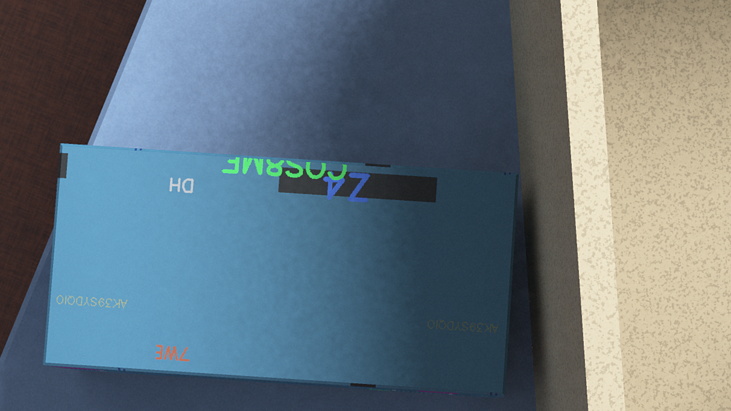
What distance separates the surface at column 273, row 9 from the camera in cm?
79.6cm.
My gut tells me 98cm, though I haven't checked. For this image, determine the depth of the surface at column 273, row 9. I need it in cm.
79.6cm.
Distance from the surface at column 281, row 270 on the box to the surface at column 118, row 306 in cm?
4.8cm.
